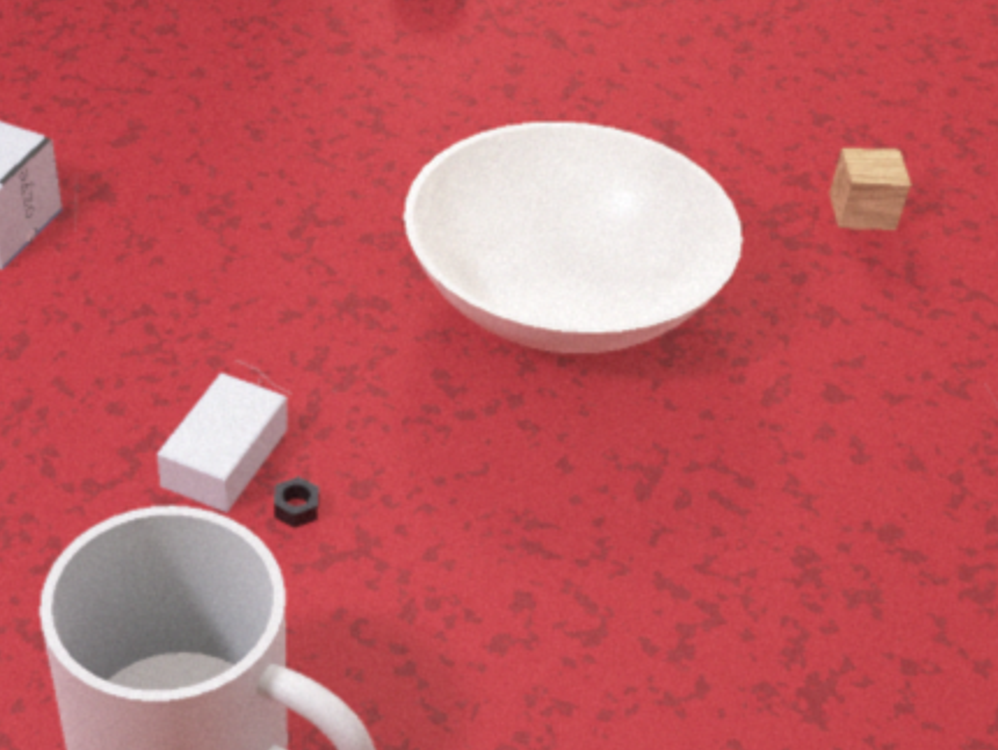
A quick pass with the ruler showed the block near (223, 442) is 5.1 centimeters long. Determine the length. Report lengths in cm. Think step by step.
Actual span ≈ 5.1 cm (your figure)
Answer: 5.1 cm
